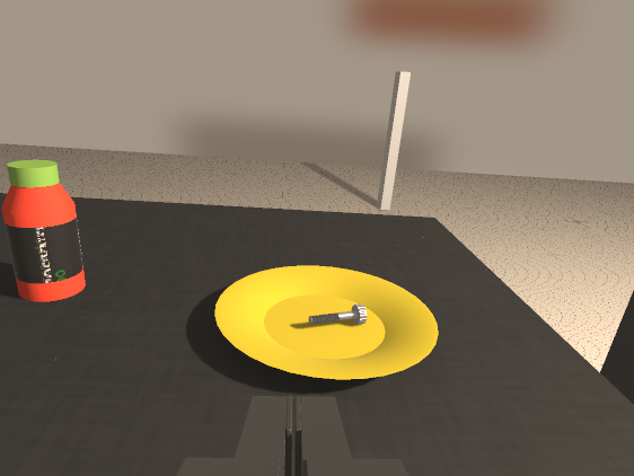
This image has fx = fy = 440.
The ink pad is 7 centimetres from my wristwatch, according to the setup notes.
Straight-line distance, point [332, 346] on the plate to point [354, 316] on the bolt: 3 centimetres.
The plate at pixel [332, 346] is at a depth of 28 centimetres.
